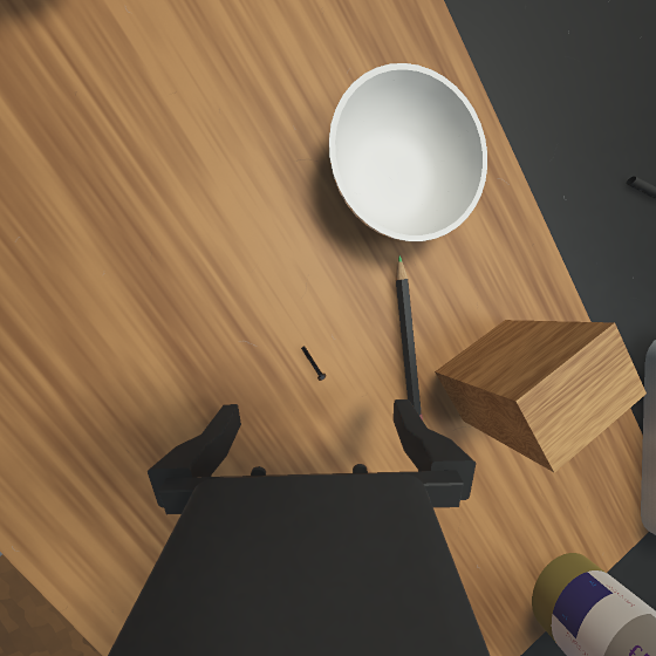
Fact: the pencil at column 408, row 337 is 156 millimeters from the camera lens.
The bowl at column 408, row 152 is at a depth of 154 millimeters.
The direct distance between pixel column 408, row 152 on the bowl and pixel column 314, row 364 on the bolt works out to 132 millimeters.
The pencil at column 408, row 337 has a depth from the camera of 156 millimeters.
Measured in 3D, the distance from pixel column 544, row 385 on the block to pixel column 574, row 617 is 177 millimeters.
